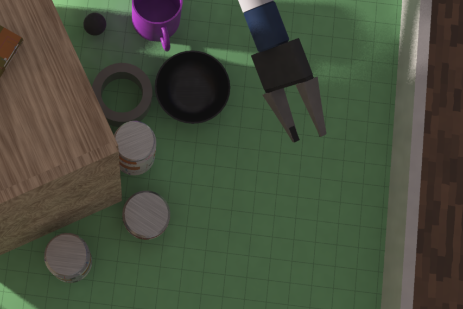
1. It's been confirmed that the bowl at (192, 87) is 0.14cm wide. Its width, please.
About 14cm, going by the photo. Is 0.14cm a typo?
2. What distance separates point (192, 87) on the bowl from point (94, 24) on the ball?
About 21cm.
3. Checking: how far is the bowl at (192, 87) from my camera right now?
About 191cm.
